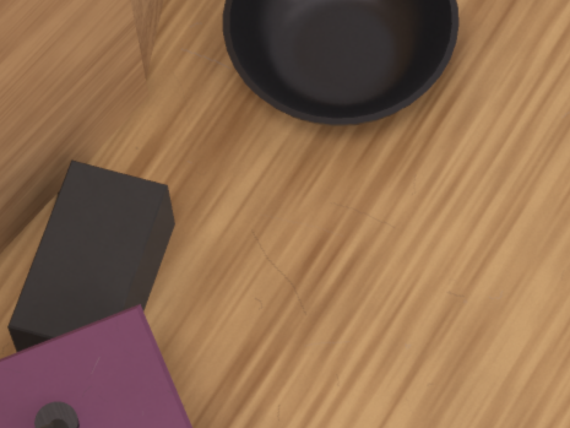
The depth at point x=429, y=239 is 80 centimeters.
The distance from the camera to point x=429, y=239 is 80 centimeters.
